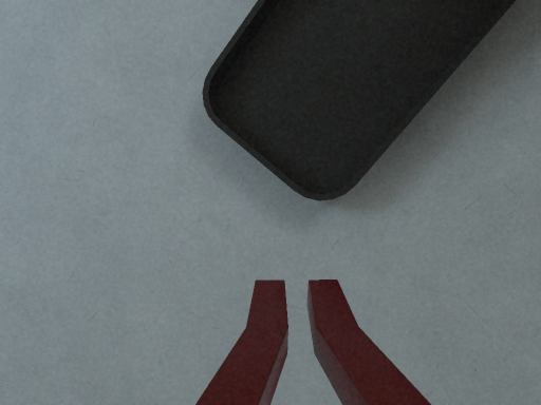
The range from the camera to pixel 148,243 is 28.3 centimetres.
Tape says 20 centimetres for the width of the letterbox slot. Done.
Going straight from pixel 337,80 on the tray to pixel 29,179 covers 28.7 centimetres.
